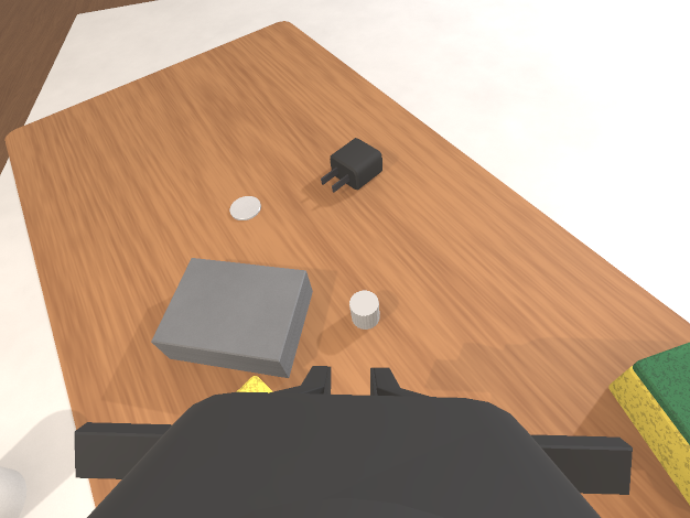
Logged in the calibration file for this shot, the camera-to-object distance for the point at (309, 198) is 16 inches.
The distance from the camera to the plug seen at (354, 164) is 15 inches.
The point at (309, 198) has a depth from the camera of 16 inches.
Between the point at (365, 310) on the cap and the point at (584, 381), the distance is 6 inches.
